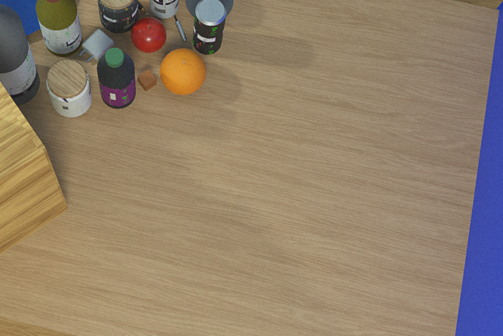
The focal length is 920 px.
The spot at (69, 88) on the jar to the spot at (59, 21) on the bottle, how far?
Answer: 0.11m
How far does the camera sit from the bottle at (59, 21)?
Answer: 1.55m
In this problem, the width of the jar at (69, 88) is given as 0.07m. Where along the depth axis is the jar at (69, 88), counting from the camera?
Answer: 1.56m
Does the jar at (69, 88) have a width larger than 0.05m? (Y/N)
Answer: Y
